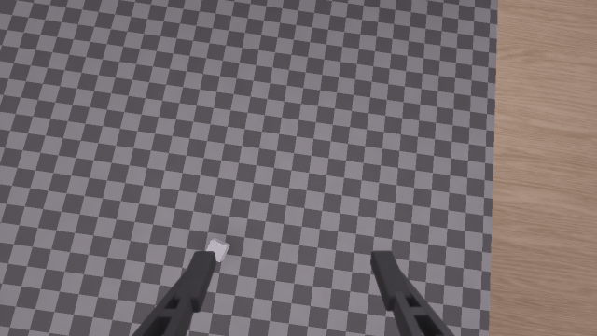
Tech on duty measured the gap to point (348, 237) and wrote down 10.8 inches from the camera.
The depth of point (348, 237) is 10.8 inches.
